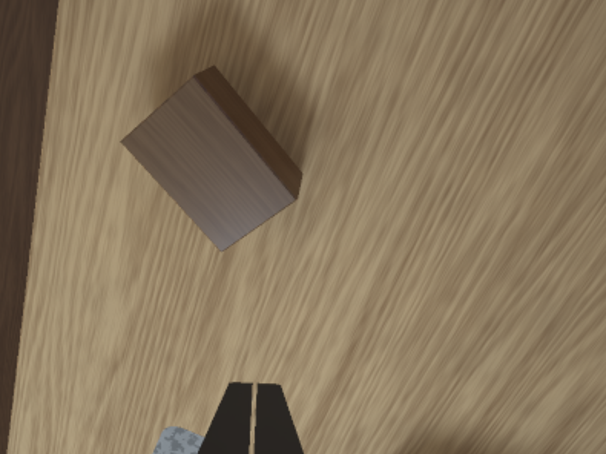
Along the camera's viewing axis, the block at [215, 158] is 20 cm out.
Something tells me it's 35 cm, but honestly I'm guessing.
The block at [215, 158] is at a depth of 20 cm.
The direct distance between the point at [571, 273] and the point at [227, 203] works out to 18.4 cm.
